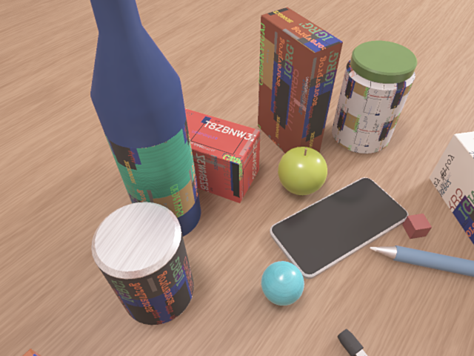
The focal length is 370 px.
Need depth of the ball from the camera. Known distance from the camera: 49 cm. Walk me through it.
Distance from the camera = 49.0 cm (given)
Answer: 49.0 cm
